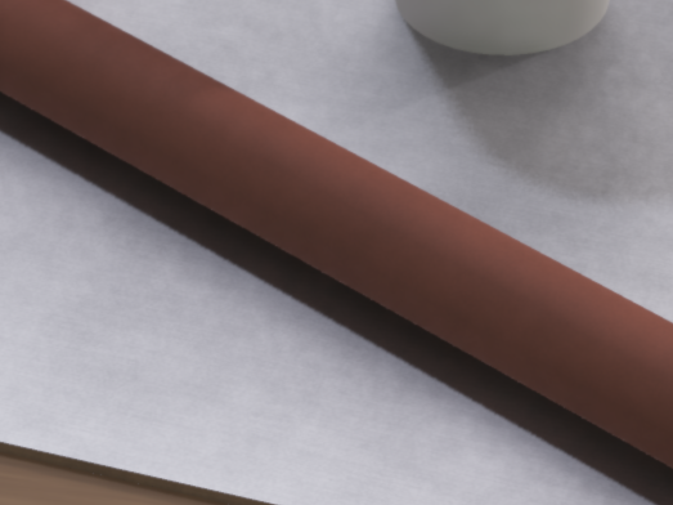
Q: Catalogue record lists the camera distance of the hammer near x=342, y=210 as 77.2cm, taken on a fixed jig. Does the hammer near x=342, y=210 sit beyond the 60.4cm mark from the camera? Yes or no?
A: yes
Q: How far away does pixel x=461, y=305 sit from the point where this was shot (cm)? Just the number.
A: 75.4
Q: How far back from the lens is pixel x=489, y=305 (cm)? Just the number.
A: 75
